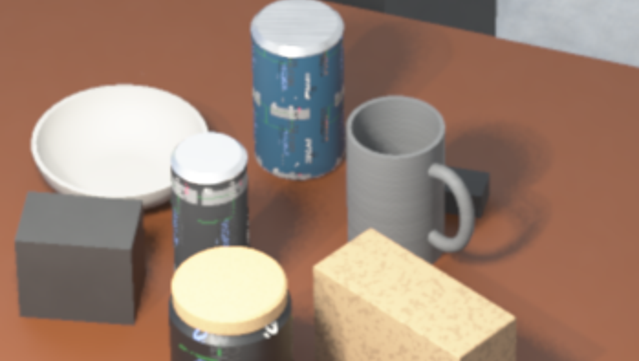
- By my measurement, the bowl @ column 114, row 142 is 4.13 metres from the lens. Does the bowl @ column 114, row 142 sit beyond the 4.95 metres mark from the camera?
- No.
